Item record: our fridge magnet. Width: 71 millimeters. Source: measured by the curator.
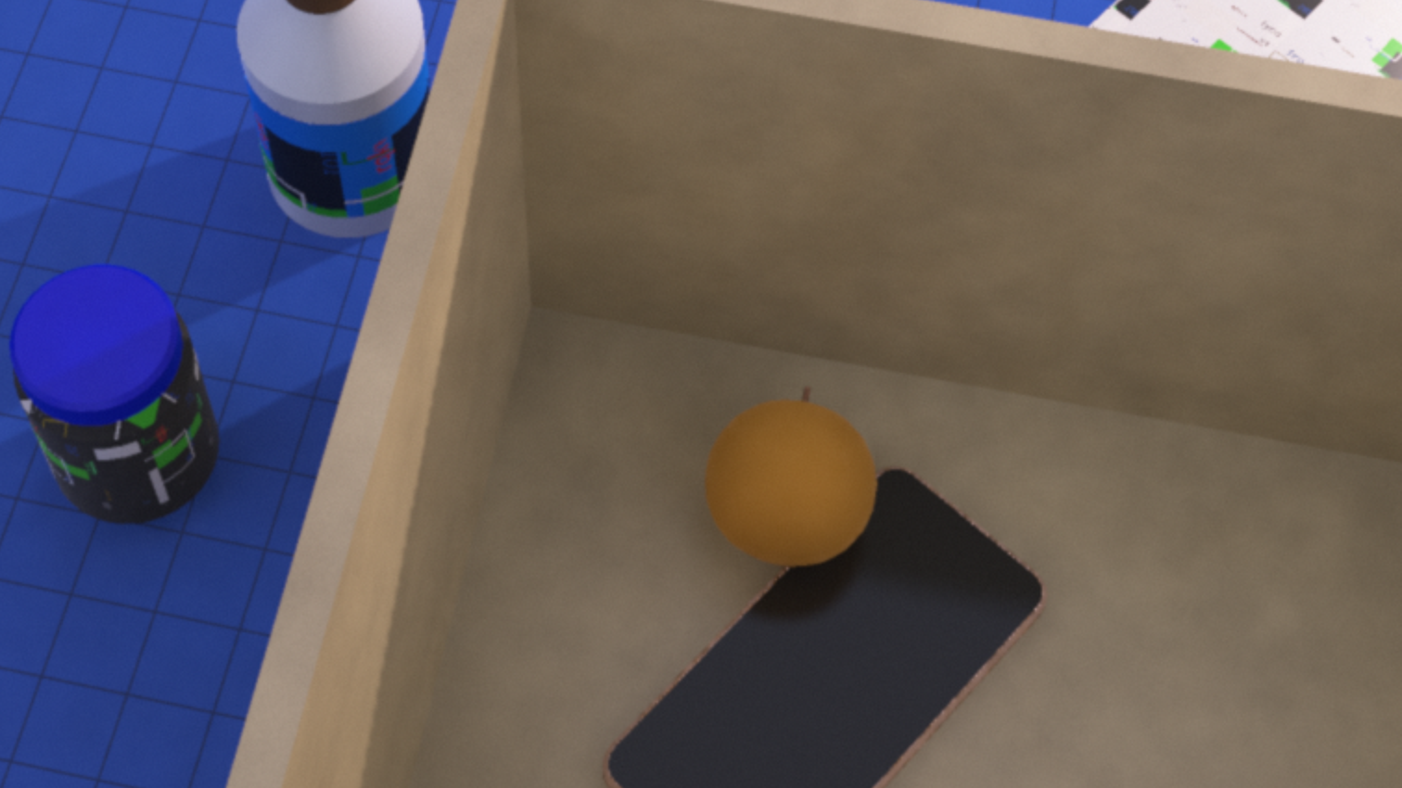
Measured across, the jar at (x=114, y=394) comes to 59 millimeters.
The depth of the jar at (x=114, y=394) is 812 millimeters.
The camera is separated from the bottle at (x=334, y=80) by 872 millimeters.
